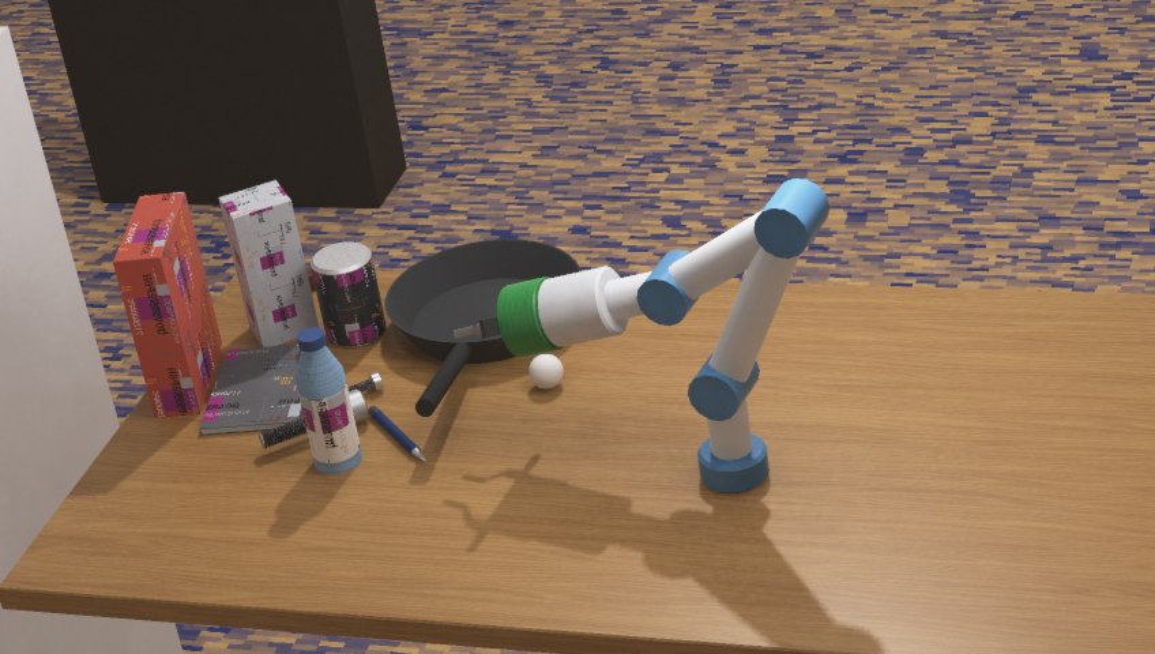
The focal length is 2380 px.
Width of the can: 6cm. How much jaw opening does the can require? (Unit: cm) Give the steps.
Real size ≈ 6.0 cm (your figure)
No estimate is needed, so the answer is 6.0 cm.
